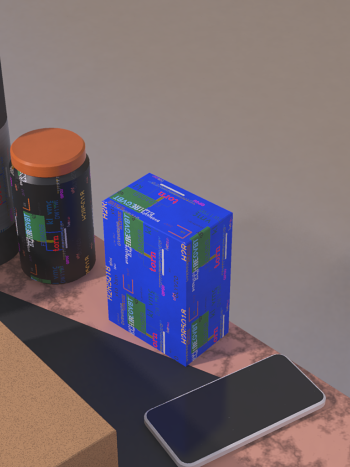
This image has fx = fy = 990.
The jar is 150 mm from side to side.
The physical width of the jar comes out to 150 mm.
